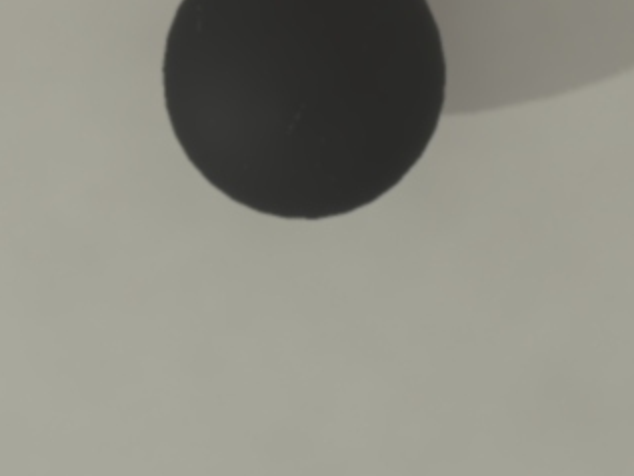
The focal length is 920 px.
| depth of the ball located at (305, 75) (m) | 0.187 |
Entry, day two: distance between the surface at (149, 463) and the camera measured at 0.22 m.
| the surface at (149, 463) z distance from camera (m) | 0.22 |
